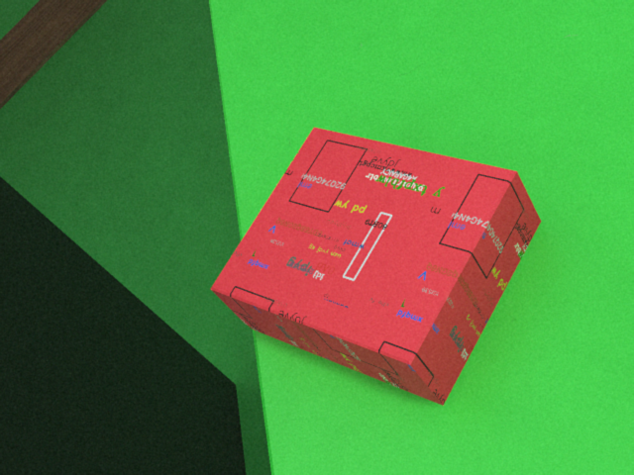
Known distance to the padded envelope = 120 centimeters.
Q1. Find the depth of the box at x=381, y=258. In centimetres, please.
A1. 35.5 centimeters

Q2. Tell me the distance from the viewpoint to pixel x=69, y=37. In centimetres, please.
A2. 198.1 centimeters

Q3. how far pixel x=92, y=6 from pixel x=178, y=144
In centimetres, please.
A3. 50.4 centimeters

